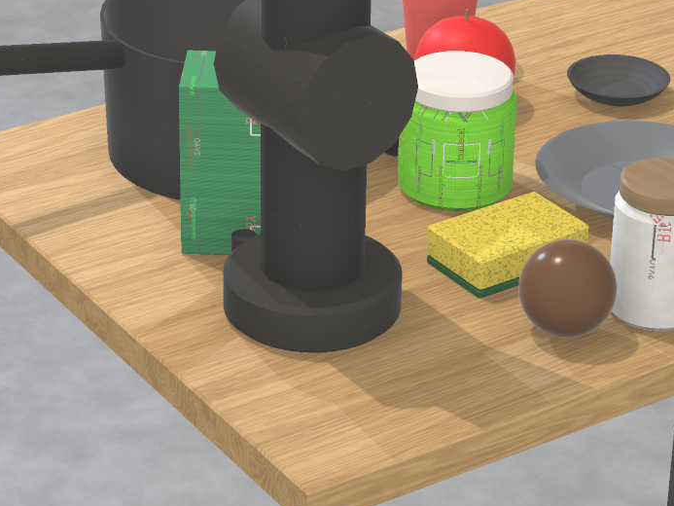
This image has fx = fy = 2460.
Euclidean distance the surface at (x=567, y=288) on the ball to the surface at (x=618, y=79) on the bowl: 0.4 metres
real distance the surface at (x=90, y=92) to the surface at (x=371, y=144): 2 metres
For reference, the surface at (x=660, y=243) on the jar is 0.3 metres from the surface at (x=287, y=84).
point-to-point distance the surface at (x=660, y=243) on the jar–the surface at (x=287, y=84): 0.3 metres
